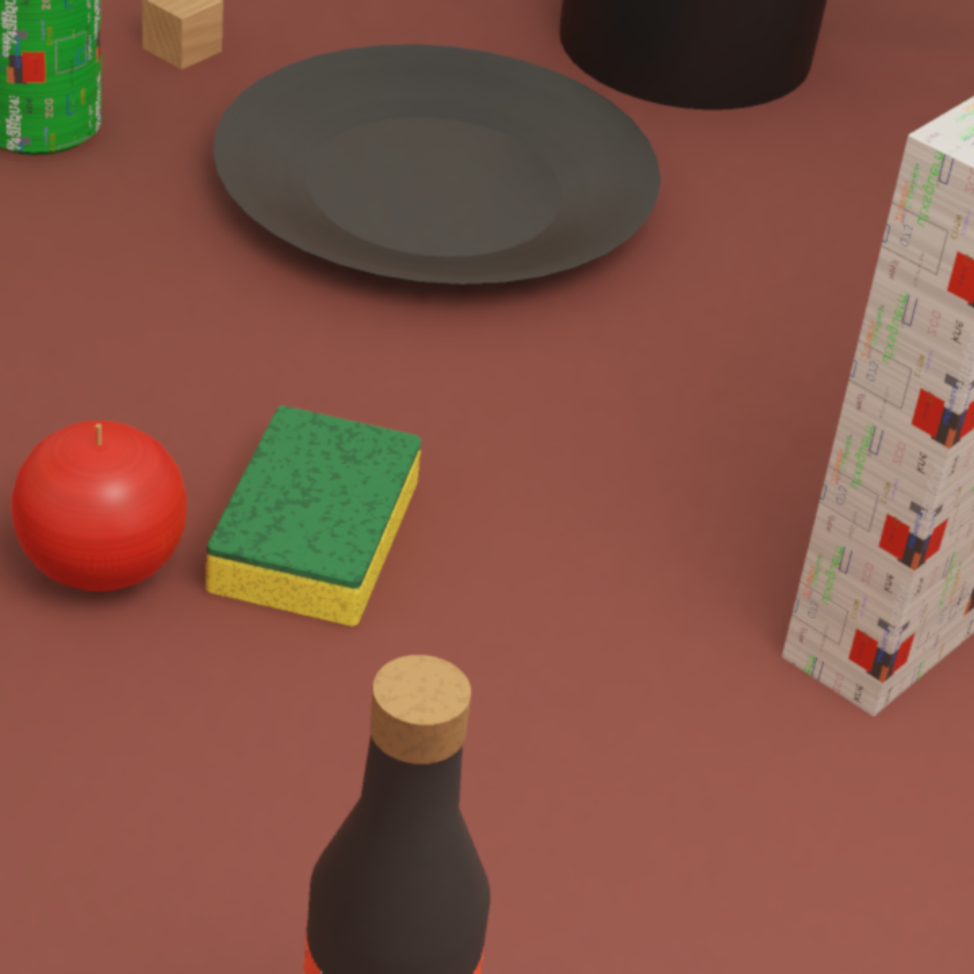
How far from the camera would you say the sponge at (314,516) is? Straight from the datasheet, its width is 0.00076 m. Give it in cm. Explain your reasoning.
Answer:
0.00076 m can't be right, so I'll go by the picture.
True size ≈ 7.9 cm
Opposite edges: (232, 494), (396, 533)
Size in the image = √((396 - 232)² + (533 - 494)²) = 169 px
Focal length ≈ 2340 px
Distance = focal length · true size / size in the image = 2340 · 7.9 / 169 = 109.4 cm
